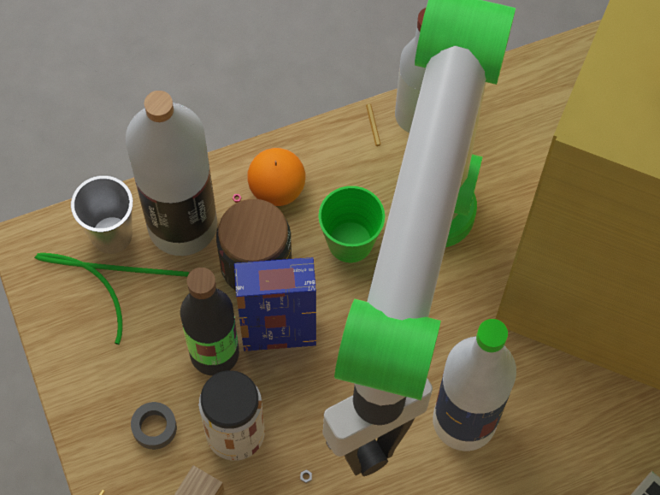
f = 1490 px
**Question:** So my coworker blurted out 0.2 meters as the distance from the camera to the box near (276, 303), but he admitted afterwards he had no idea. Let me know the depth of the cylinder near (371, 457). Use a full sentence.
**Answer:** The scene depth at the cylinder near (371, 457) is 1.59 meters.

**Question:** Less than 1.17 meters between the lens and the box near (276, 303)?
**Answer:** No.

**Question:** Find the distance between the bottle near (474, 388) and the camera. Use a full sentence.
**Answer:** The camera is separated from the bottle near (474, 388) by 1.57 meters.

